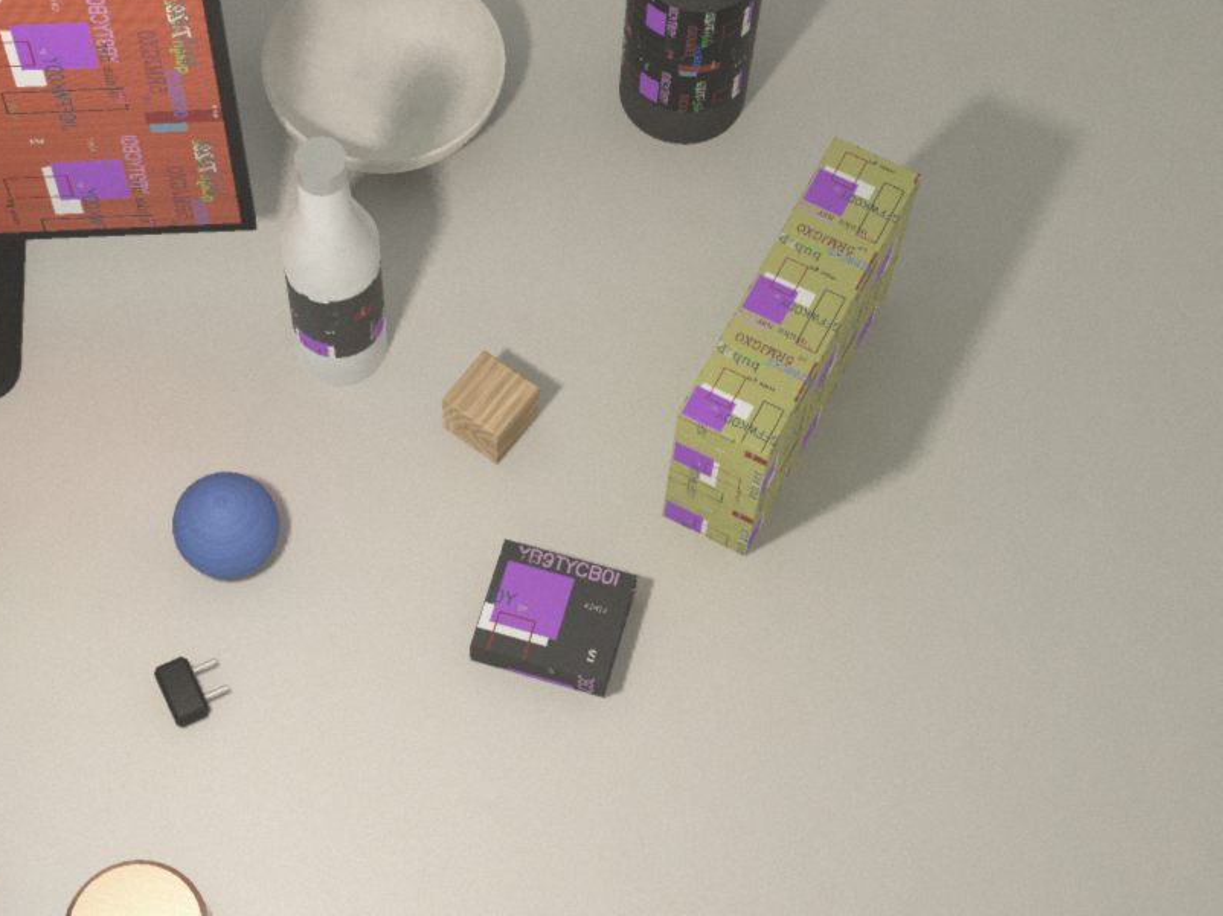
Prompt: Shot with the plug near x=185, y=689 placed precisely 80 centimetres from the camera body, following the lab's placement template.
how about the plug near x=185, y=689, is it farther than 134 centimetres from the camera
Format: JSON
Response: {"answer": false}

